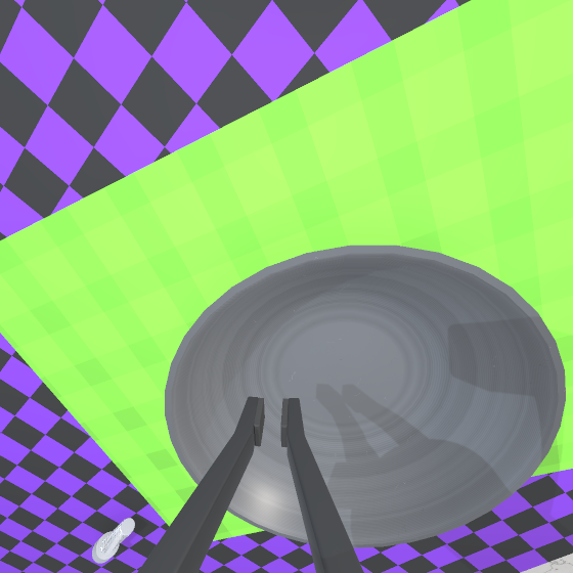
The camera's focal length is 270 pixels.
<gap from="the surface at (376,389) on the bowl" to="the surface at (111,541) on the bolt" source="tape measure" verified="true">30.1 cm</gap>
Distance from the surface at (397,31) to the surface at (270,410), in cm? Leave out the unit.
23.9
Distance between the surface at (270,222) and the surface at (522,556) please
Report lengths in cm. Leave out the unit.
40.2
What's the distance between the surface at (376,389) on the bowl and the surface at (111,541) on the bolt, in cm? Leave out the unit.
30.1
